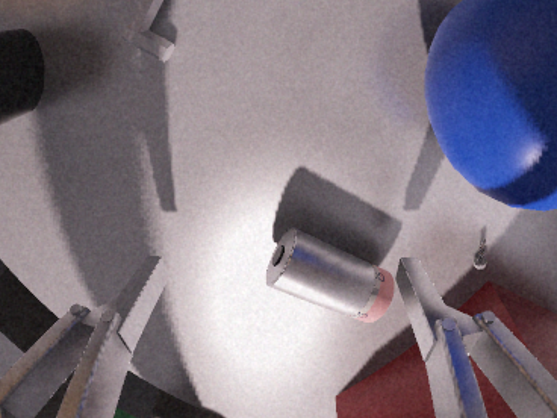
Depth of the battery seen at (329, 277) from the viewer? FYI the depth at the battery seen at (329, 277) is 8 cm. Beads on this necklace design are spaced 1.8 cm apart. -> 8 cm
